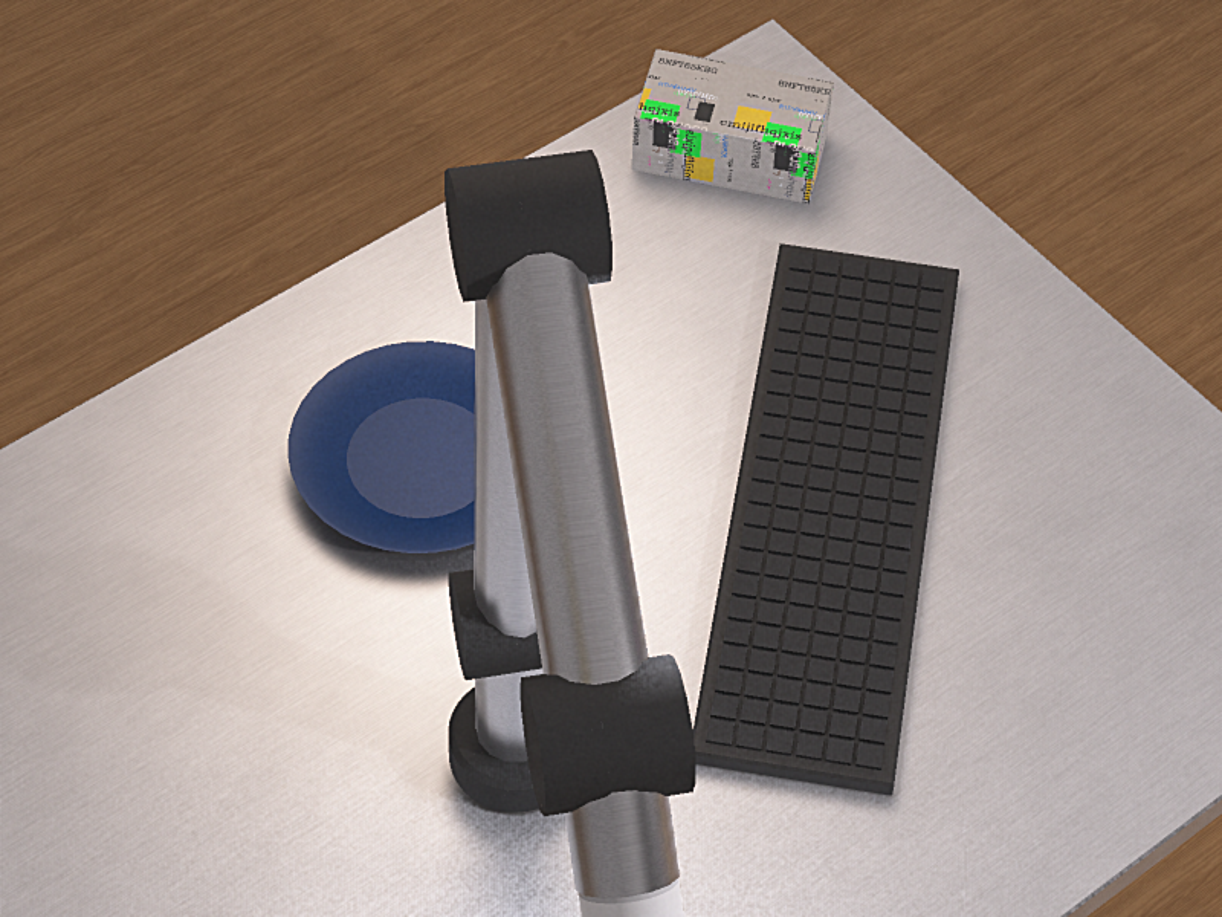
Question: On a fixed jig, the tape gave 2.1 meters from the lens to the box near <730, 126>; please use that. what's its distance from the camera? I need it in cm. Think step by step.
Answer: Depth ~ 210.0 cm (given)
There's nothing to calculate: the depth is 210.0 cm.
